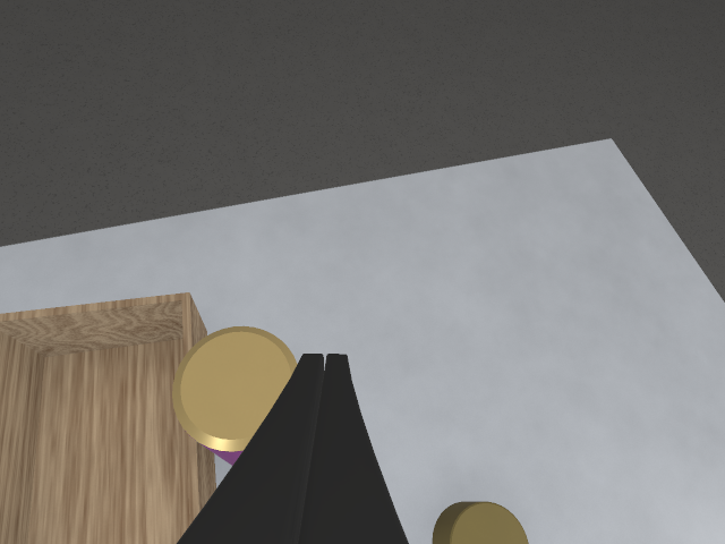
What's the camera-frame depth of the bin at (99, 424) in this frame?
293mm

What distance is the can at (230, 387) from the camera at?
190mm

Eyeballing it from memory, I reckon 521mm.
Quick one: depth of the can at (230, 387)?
190mm

